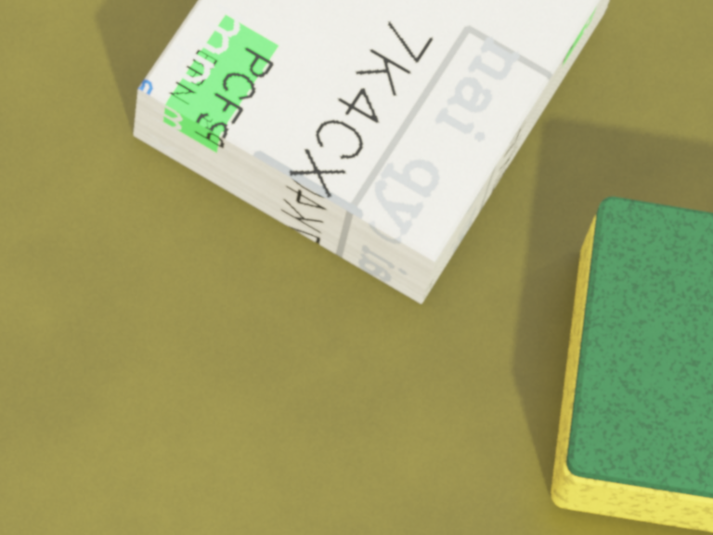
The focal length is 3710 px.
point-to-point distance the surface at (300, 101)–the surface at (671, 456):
110 mm
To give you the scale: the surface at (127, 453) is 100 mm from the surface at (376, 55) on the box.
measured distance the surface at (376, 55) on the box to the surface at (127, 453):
100 mm
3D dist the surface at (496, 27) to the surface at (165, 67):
72 mm
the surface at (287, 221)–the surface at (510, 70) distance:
58 mm
